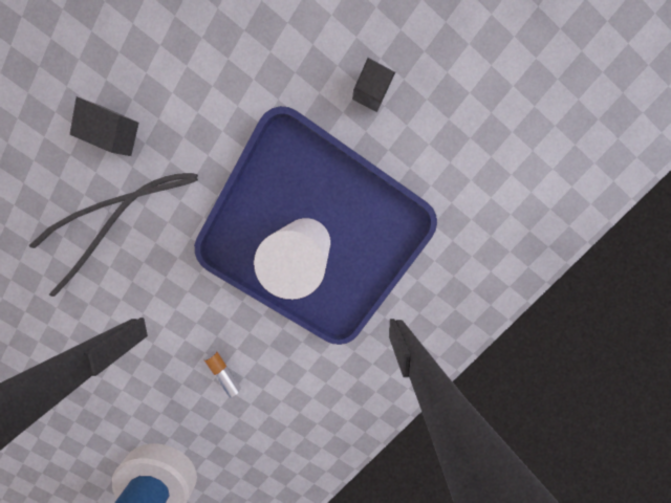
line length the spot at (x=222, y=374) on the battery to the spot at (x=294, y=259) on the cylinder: 184 mm
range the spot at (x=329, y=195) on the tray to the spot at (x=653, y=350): 543 mm
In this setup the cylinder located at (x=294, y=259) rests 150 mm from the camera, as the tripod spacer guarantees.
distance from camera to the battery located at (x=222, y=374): 248 mm
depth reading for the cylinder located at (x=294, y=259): 150 mm
